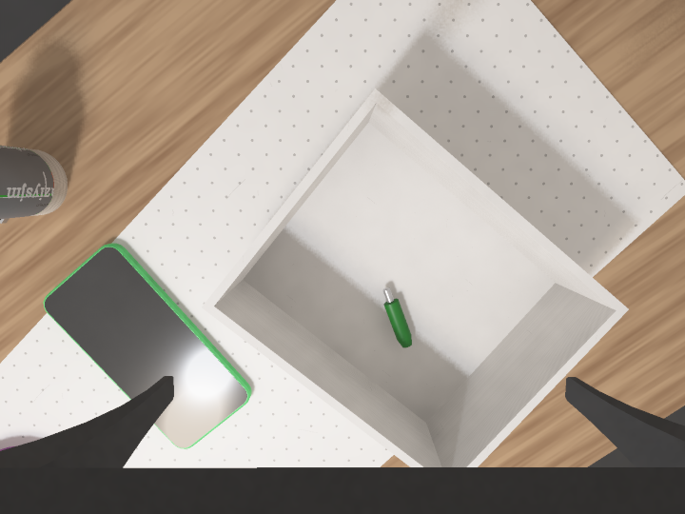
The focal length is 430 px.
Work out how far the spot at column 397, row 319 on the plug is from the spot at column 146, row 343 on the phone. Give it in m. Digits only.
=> 0.187
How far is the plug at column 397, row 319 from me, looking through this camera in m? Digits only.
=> 0.316
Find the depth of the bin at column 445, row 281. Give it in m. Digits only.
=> 0.323
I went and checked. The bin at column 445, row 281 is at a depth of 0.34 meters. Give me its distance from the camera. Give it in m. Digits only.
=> 0.34
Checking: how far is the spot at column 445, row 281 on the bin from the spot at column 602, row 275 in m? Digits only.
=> 0.126
